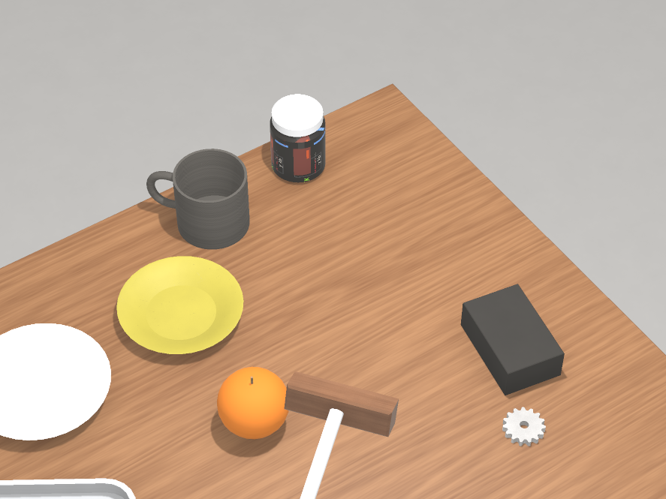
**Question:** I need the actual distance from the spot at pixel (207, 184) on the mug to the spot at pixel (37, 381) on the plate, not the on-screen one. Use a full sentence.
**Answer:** Measured point to point, the spot at pixel (207, 184) on the mug and the spot at pixel (37, 381) on the plate are 0.33 m apart.

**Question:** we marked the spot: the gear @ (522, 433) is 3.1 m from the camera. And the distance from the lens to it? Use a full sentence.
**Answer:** The scene depth at the gear @ (522, 433) is 3.1 m.

